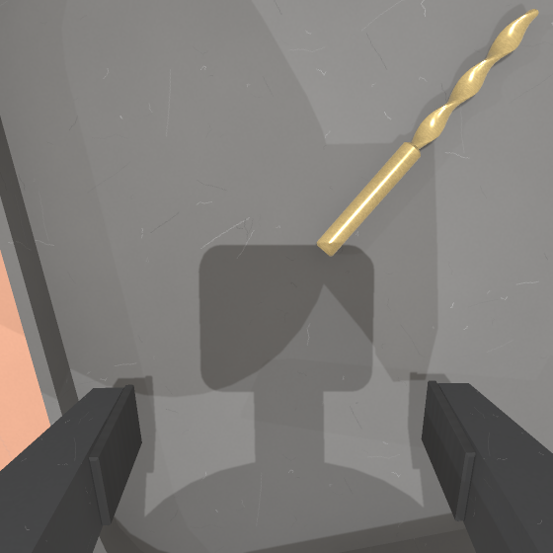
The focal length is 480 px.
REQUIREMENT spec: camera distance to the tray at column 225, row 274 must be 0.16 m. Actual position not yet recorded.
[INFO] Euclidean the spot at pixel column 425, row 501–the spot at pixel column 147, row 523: 0.08 m.
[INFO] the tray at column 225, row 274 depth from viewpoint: 0.12 m.
